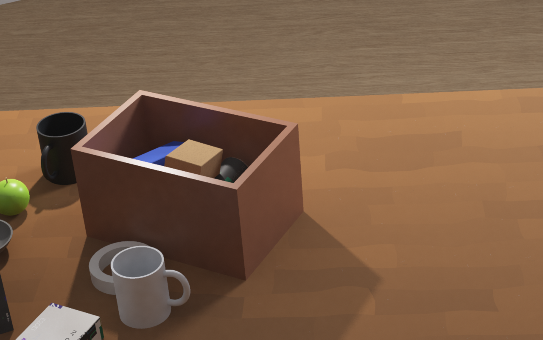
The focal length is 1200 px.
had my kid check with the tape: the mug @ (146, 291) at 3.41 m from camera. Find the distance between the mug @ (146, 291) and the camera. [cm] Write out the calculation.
Depth = 341.0 cm (as stated)
There's nothing to calculate: the depth is 341.0 cm.
